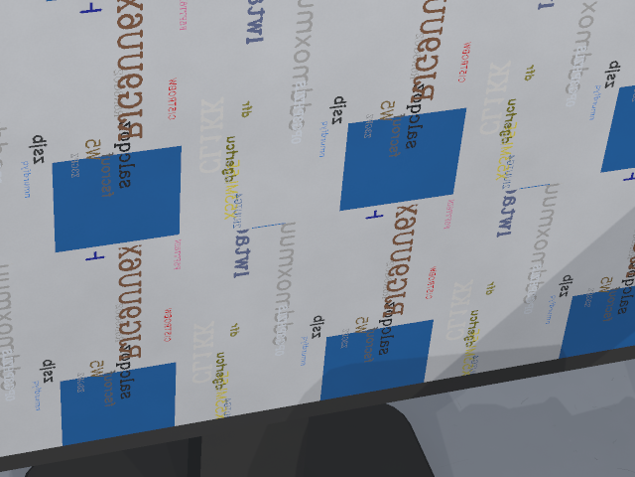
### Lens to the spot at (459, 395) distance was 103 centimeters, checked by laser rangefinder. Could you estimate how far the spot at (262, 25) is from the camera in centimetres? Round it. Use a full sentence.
The depth of the spot at (262, 25) is 70 centimeters.

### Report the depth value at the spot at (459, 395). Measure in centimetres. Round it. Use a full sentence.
The distance between the lens and the spot at (459, 395) is 103 centimeters.

